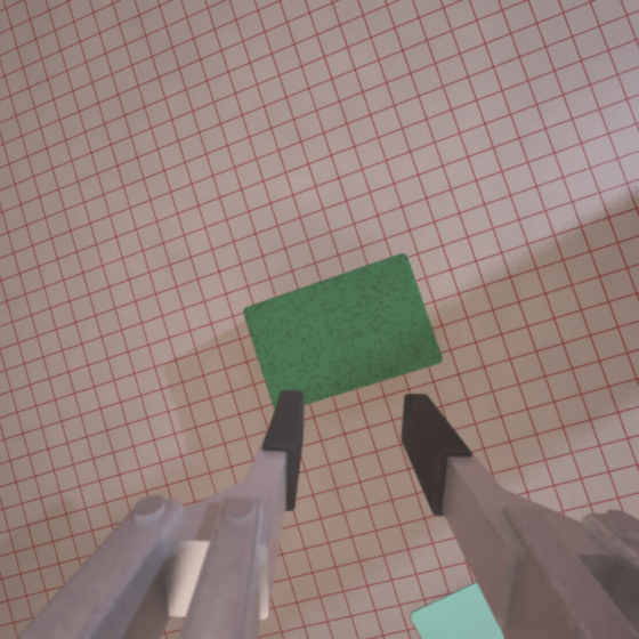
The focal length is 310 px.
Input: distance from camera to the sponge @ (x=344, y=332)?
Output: Around 6 inches
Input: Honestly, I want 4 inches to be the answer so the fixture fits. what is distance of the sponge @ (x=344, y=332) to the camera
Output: Around 6 inches
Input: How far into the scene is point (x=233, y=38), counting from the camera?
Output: Around 8 inches
